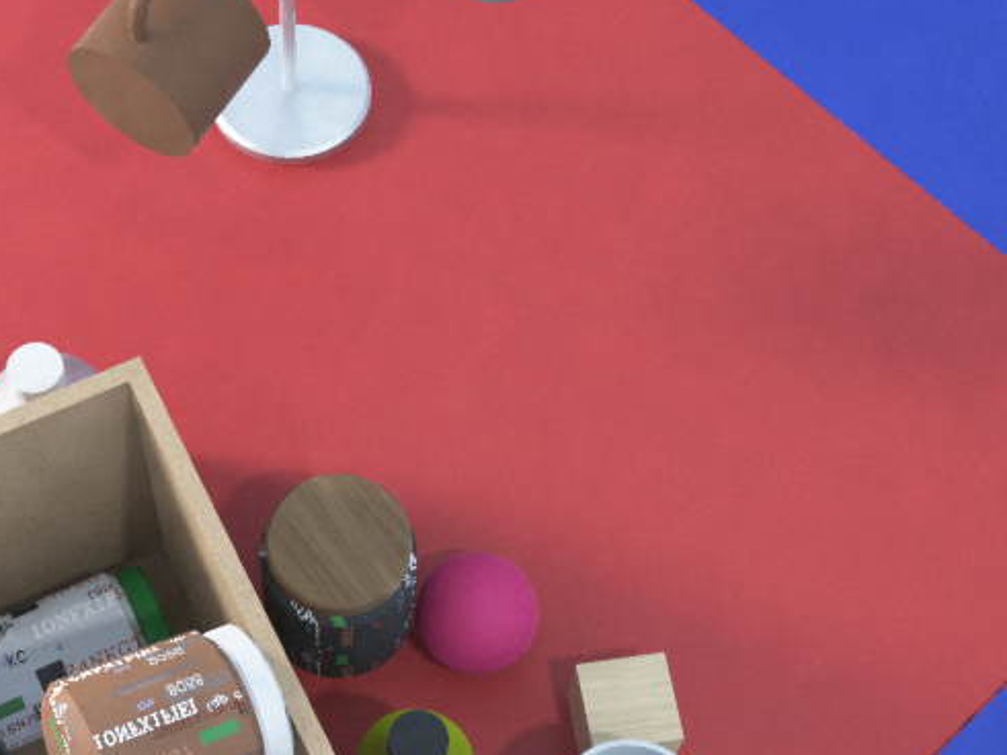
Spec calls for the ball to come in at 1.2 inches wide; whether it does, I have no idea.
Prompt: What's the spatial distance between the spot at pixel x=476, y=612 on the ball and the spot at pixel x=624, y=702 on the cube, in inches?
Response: 3.7 inches

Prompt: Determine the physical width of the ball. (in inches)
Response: 2.6 inches

